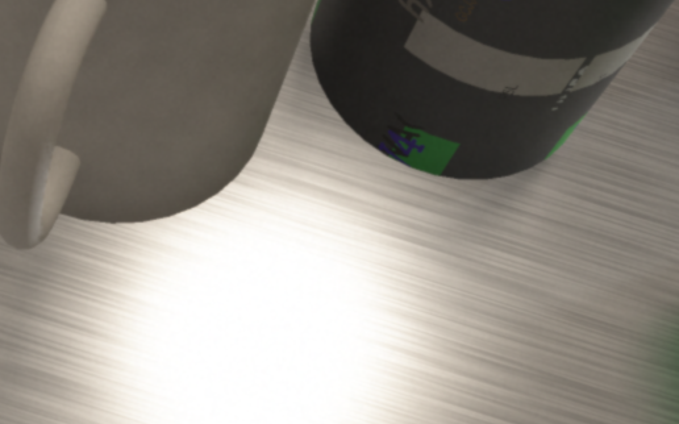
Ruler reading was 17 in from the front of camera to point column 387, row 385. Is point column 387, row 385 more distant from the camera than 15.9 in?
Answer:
Yes
